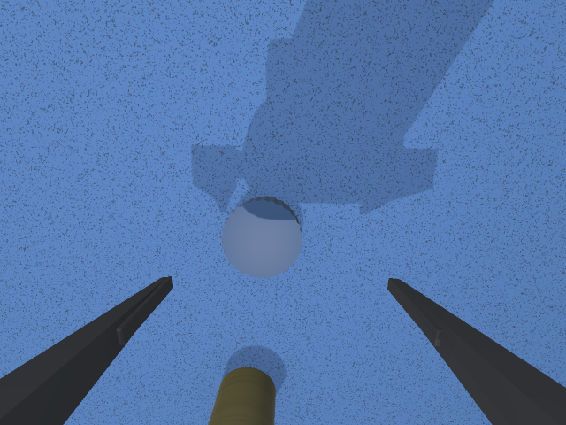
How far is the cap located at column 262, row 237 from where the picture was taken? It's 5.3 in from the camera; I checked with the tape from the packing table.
5.3 in
